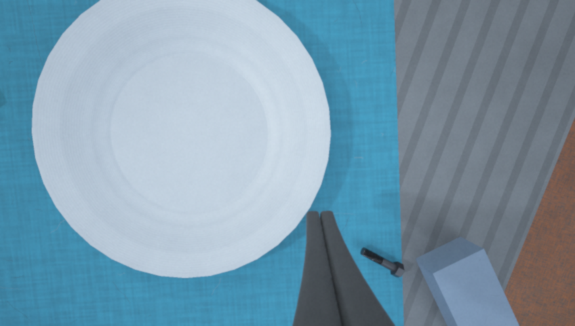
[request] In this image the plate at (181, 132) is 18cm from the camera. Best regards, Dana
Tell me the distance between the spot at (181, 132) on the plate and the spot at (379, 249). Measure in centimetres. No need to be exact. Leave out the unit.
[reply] 16
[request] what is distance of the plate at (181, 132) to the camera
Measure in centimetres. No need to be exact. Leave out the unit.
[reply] 18
